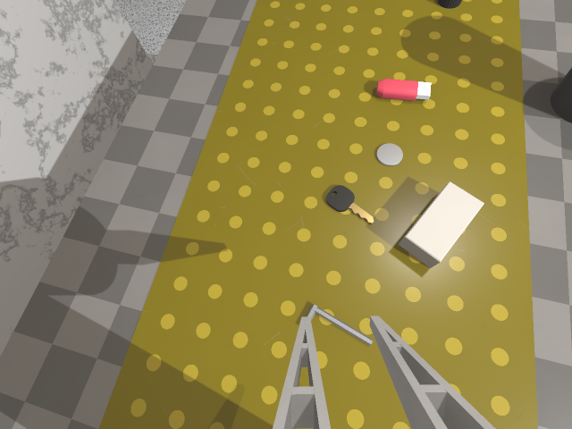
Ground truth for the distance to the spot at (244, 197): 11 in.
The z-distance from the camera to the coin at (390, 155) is 11 in.
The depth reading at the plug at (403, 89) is 11 in.
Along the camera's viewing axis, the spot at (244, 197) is 11 in out.
